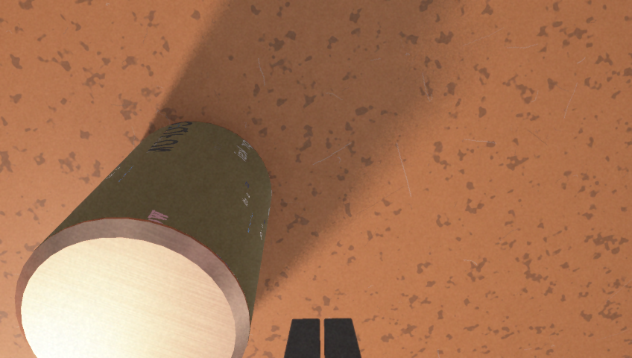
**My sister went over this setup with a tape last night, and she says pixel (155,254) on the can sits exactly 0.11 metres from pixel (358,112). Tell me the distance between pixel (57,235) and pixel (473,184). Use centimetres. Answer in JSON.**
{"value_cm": 16.4}

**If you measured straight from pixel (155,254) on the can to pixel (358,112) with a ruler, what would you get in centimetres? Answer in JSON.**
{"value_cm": 11}

